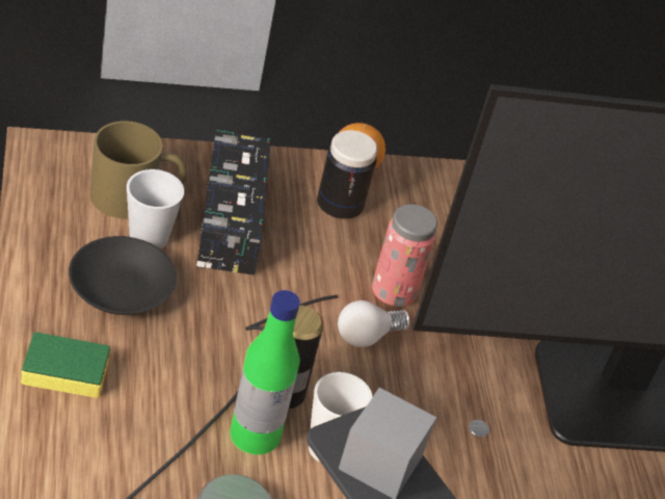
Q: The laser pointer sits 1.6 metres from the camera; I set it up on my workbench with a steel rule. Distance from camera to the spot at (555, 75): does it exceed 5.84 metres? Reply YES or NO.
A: NO
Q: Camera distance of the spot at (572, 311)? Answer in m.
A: 1.72
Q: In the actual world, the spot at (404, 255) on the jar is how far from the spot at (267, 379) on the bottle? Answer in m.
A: 0.31
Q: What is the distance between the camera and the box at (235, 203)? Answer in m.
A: 1.88
